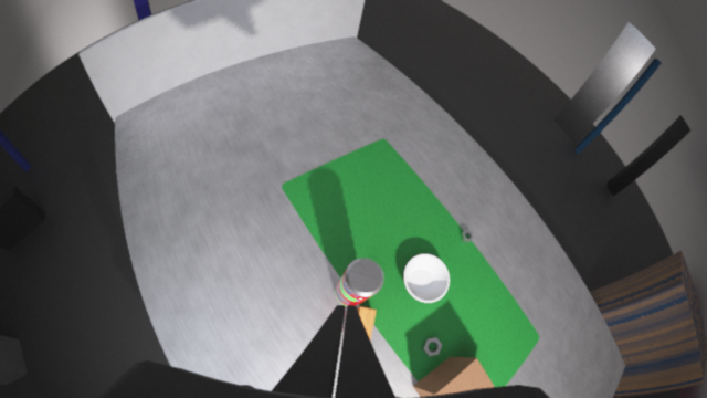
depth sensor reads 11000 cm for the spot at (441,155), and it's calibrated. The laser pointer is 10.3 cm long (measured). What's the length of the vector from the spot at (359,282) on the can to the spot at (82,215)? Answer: Around 184.4 cm.
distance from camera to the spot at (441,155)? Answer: That 11000 cm doesn't fit this picture. I'd estimate 65.8 cm.
